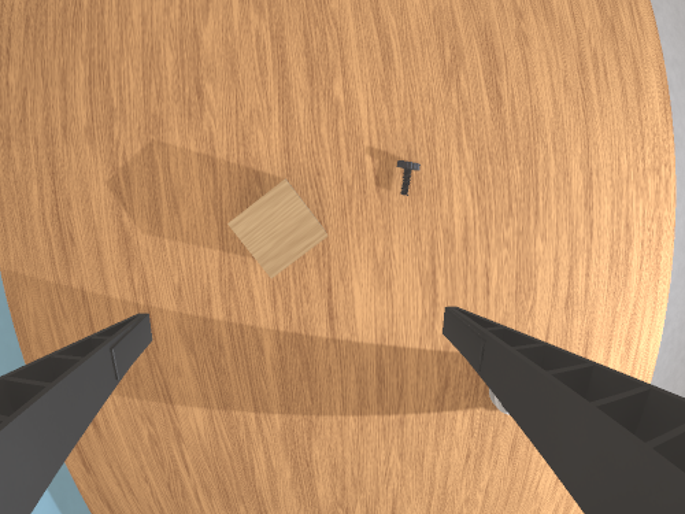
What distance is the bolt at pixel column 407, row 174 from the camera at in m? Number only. 0.395
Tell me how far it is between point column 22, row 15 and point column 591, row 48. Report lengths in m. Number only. 0.748
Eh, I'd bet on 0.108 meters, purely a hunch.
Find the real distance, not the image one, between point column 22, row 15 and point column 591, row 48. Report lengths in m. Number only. 0.748
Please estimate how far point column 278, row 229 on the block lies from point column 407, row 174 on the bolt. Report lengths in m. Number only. 0.149
